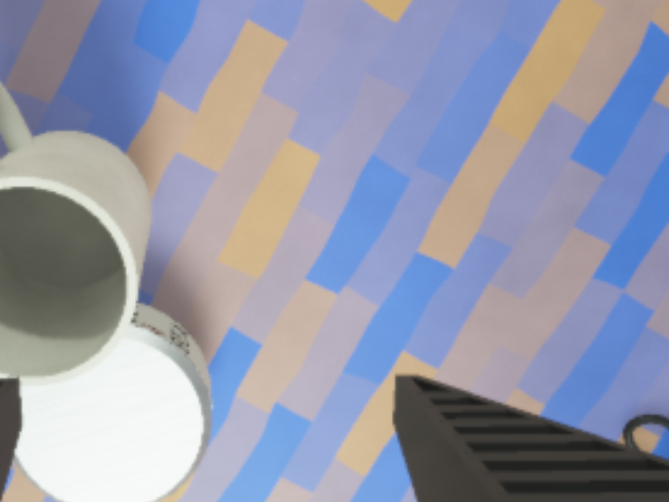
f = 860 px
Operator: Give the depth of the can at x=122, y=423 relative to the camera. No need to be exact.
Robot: 34 centimetres
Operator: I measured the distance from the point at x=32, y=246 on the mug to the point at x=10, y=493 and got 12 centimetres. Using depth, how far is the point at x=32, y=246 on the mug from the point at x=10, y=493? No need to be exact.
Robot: 12 centimetres
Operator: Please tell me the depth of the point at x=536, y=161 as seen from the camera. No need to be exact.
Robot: 37 centimetres
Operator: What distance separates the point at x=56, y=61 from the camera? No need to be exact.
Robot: 33 centimetres
